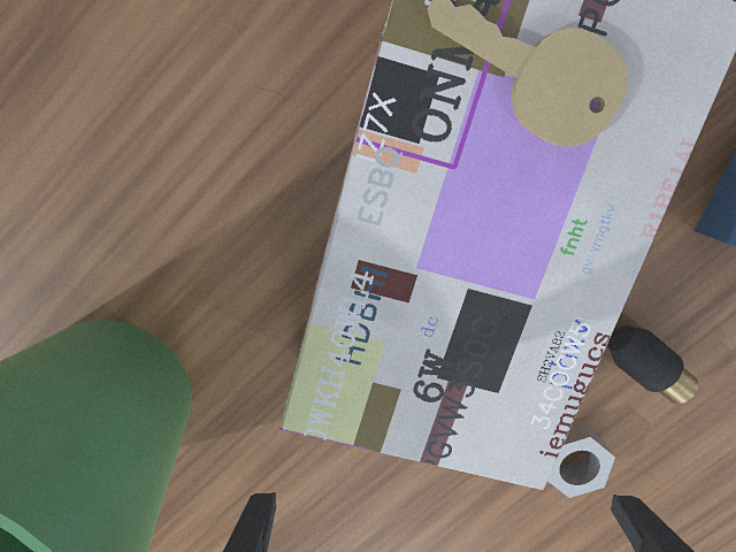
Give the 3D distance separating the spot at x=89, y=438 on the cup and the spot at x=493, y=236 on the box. Roughly 4.8 inches.
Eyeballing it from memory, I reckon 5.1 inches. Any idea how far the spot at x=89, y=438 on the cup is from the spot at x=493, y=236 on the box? Roughly 4.8 inches.
